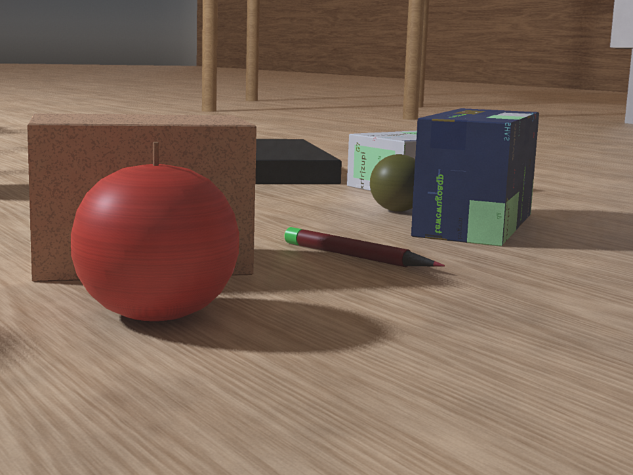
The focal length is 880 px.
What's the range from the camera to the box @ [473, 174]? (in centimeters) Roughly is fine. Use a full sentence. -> The camera sees the box @ [473, 174] at a depth of 56 centimetres.
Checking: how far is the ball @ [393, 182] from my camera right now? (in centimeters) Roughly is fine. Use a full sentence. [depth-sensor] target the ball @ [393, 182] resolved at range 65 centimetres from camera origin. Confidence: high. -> The camera is separated from the ball @ [393, 182] by 65 centimetres.
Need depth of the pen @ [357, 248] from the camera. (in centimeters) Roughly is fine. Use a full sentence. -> Relative to the camera, the pen @ [357, 248] sits at a depth of 51 centimetres.
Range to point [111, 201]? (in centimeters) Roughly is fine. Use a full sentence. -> Relative to the camera, point [111, 201] sits at a depth of 36 centimetres.
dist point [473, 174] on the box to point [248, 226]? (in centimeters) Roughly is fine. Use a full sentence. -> The vector from point [473, 174] on the box to point [248, 226] has a length of 17 centimetres.
